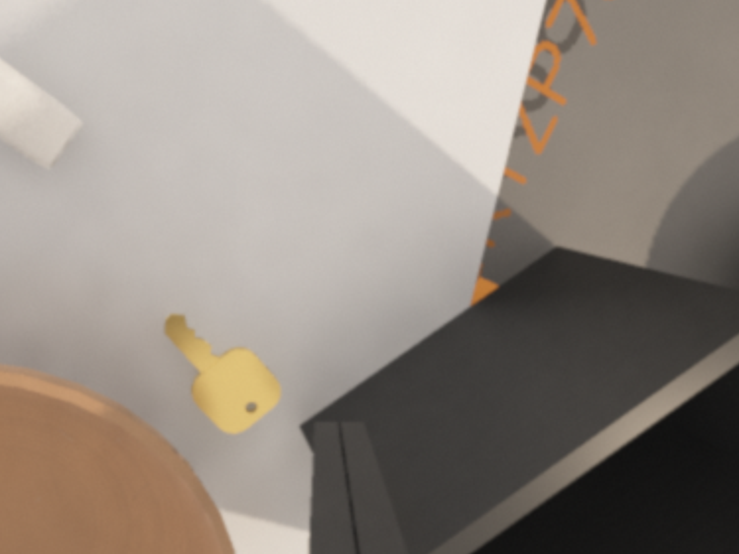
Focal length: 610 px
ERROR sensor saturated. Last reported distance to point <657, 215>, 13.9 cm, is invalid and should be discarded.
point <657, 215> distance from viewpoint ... 23.2 cm
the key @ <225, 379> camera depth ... 18.6 cm
